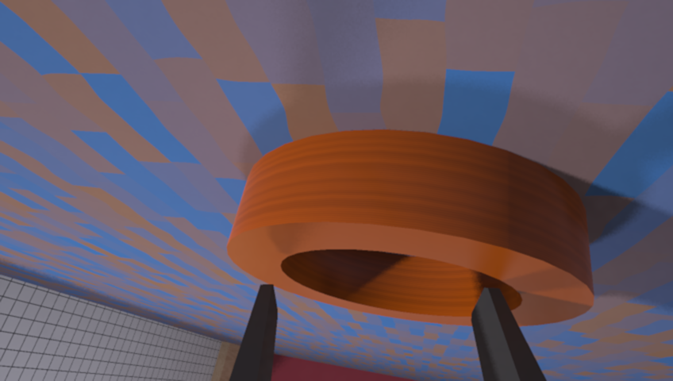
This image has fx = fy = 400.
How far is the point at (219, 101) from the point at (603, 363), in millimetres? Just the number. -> 387
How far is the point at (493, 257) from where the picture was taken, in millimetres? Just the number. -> 89
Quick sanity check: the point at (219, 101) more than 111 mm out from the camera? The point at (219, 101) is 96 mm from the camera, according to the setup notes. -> No
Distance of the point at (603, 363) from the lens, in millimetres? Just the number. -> 337
